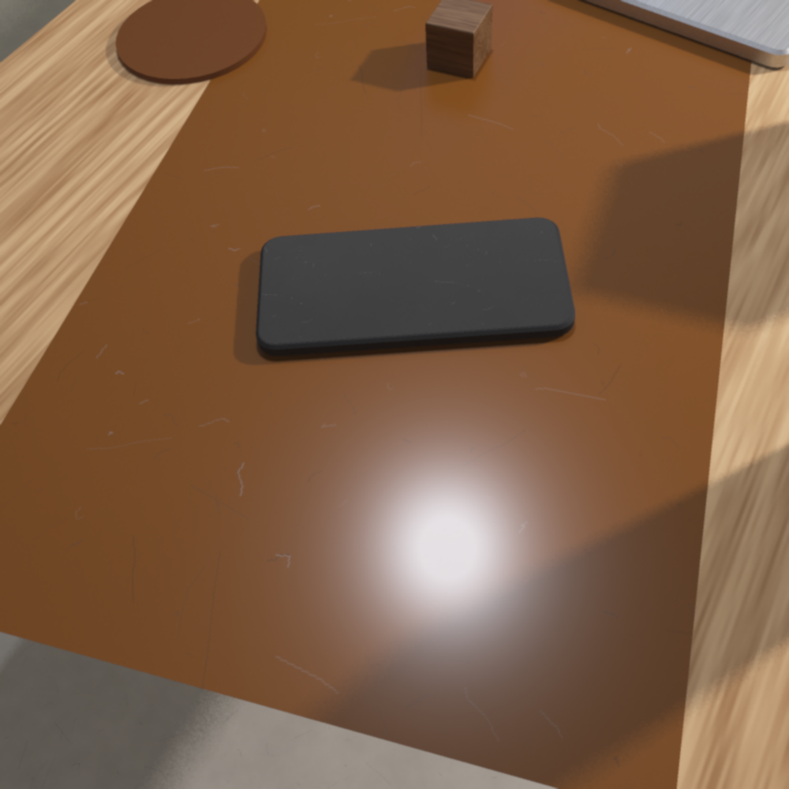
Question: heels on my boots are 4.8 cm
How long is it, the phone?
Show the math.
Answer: Depth ~ 43.0 cm
Edge pixels: (258, 297), (567, 275)
Size in the image = sqrt((567 - 258)**2 + (297 - 275)**2) = 310 px
Focal length ~ 900 px
Physical size = depth * size in the image / focal length = 43.0 * 310 / 900 = 14.8 cm
